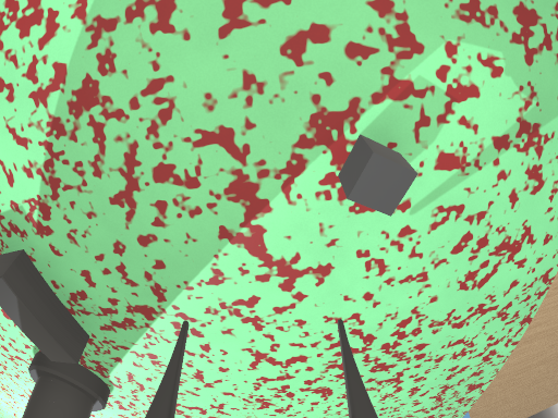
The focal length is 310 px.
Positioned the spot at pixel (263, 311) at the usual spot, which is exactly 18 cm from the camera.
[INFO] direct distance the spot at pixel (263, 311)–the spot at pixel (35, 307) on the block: 15.1 cm.
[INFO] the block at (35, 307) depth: 15.4 cm.
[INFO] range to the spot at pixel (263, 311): 18 cm.
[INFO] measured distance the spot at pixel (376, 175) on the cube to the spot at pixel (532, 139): 9.6 cm.
